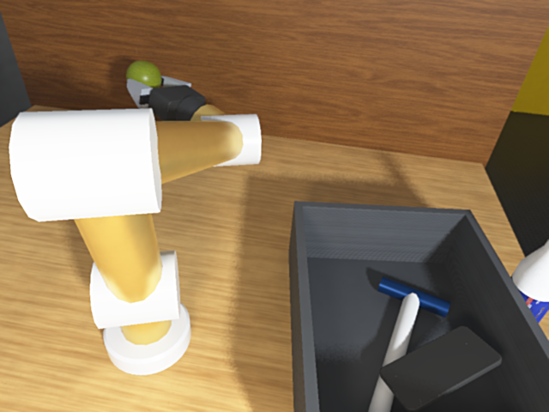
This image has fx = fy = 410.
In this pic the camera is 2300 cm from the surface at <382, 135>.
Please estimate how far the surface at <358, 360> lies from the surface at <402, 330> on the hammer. 7.9 cm
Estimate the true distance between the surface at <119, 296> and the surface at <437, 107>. 84.2 cm
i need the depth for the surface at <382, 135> 2300 cm can't be right. It looks like about 105.2 cm.
